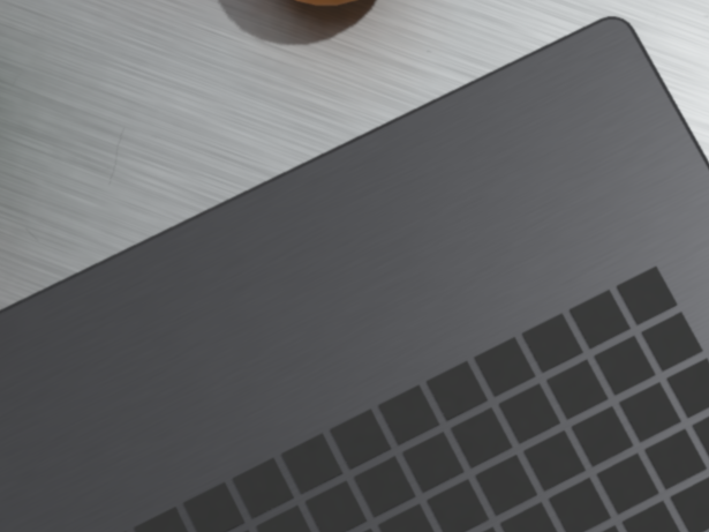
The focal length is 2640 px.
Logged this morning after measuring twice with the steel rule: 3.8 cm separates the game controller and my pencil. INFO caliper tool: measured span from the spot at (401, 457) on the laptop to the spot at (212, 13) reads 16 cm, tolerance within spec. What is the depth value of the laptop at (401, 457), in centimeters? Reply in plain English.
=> The camera is separated from the laptop at (401, 457) by 79.8 cm.
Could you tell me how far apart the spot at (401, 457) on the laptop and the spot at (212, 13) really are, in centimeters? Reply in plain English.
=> From the spot at (401, 457) on the laptop to the spot at (212, 13) it is 16 cm.
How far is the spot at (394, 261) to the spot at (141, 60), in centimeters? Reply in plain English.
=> The spot at (394, 261) and the spot at (141, 60) are 10.8 cm apart.
